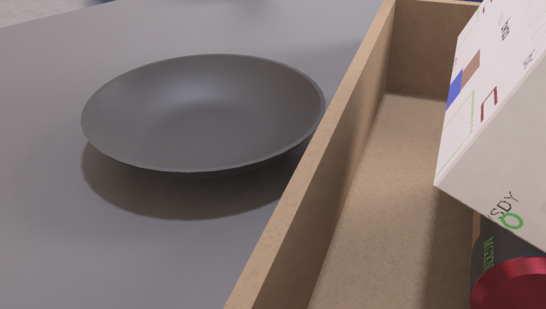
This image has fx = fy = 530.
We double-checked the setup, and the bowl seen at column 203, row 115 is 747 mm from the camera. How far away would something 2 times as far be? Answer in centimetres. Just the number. 149.4
